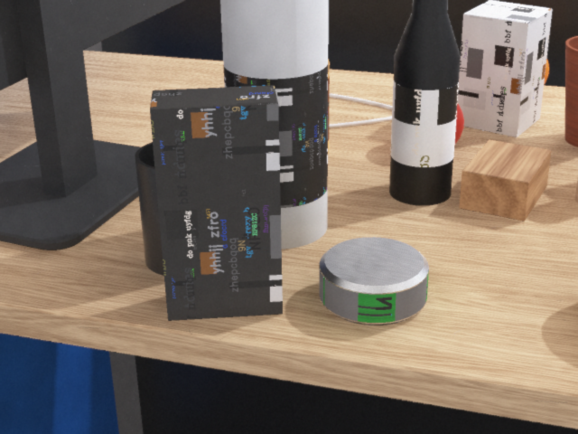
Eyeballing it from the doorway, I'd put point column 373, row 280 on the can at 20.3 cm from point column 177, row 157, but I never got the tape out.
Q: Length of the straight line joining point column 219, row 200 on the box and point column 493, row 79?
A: 46.8 cm.
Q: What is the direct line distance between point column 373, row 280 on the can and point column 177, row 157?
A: 17.2 cm.
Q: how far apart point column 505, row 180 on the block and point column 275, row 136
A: 28.4 cm.
